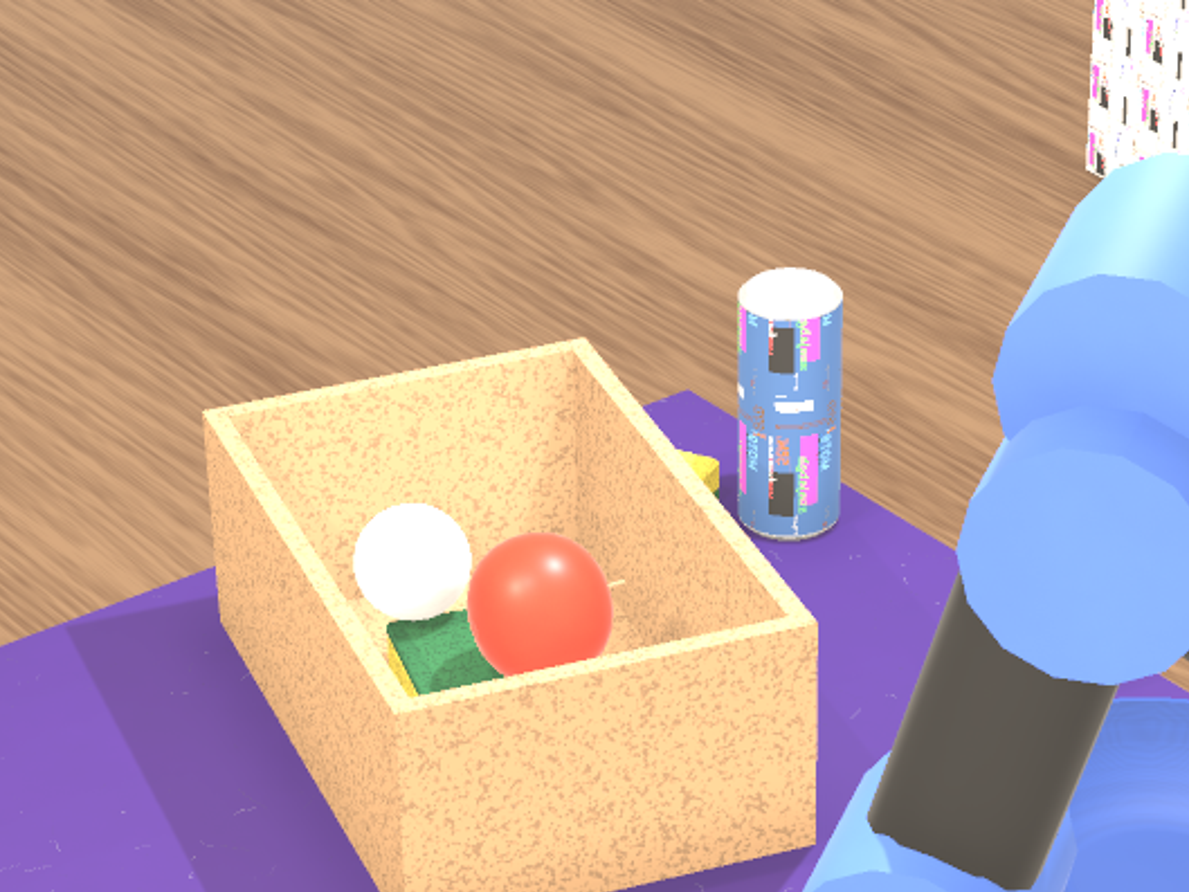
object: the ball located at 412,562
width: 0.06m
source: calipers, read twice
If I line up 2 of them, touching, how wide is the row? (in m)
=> 0.12m.
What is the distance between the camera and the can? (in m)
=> 2.28m.
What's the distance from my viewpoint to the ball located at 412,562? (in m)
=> 2.15m.
